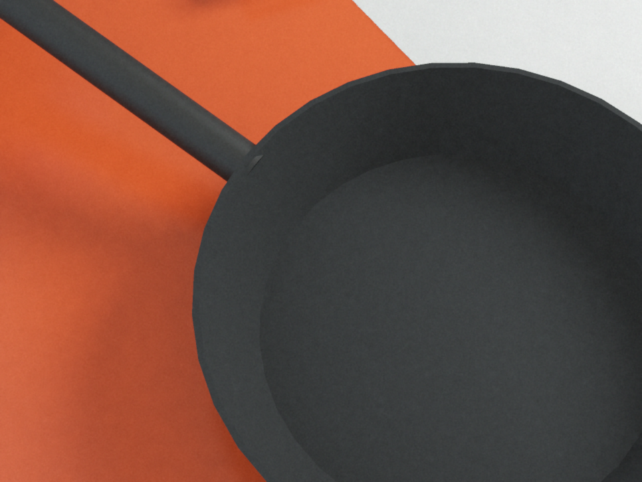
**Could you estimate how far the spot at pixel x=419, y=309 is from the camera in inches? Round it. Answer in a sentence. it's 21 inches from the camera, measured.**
The spot at pixel x=419, y=309 sits 21 inches from the camera.

